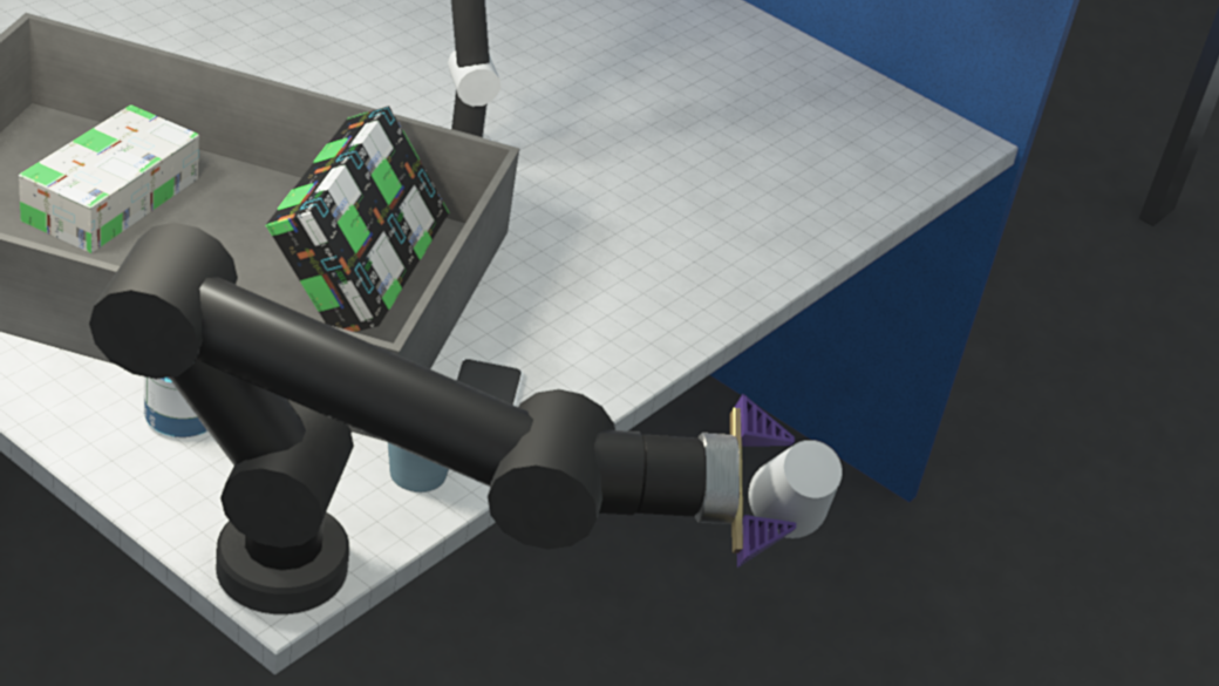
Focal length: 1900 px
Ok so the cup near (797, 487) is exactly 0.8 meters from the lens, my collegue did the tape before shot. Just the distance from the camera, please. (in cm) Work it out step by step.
Depth = 80.0 cm (as stated)
Answer: 80.0 cm
